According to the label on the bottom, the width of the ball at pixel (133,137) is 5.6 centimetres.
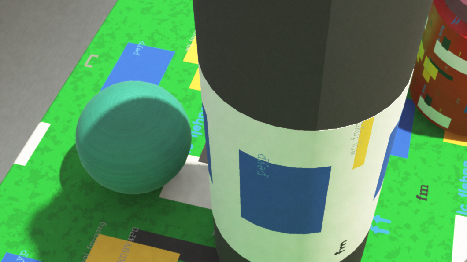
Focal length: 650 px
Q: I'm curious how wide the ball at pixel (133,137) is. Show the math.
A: Physical size ≈ 5.6 cm (given)
So the width is 5.6 cm.
